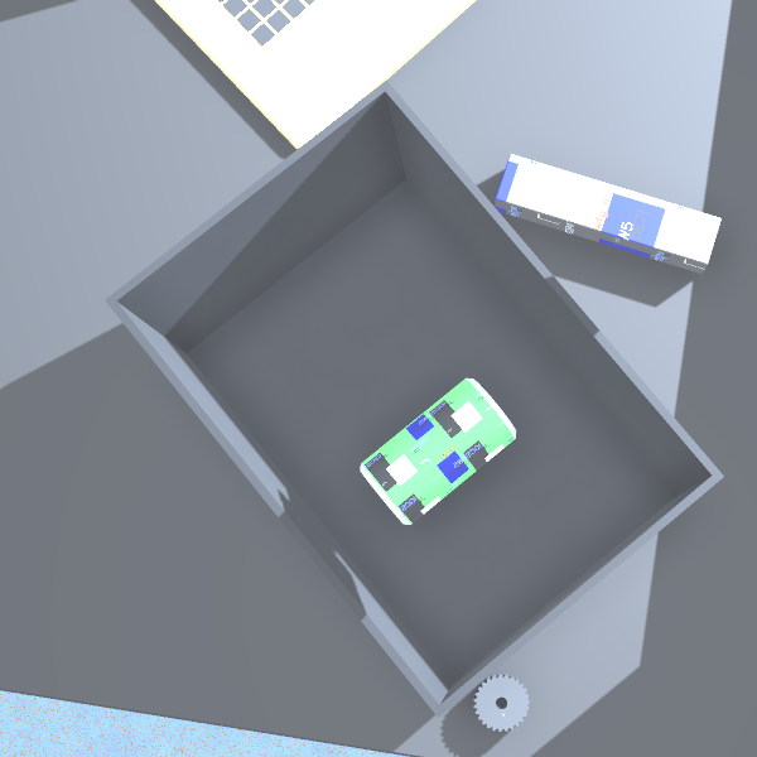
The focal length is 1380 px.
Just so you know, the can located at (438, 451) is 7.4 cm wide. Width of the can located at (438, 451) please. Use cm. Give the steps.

Physical span = 7.4 cm (your figure)
There's nothing to calculate: the width is 7.4 cm.
